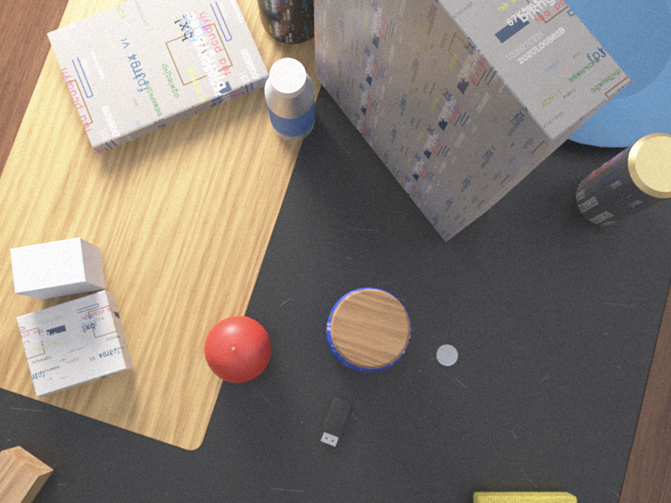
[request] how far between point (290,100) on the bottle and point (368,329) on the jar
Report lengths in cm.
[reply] 20.3
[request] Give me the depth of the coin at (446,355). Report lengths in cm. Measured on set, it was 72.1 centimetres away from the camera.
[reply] 72.1
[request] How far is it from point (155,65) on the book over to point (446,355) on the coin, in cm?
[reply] 38.9
